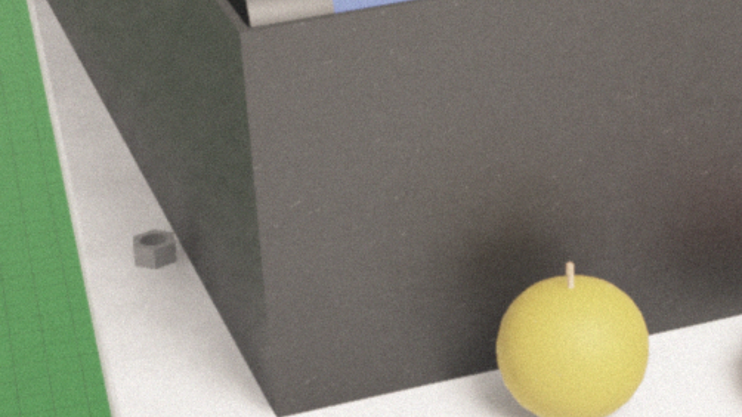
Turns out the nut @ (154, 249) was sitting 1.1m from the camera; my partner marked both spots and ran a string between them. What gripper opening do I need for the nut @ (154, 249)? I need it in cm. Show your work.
Depth ≈ 110.0 cm (as stated)
Edge pixels: (133, 249), (175, 249)
Apparent span = 175 - 133 = 42 px
Focal length ≈ 2340 px
Real span = depth * apparent span / focal length = 110.0 * 42 / 2340 = 2.0 cm
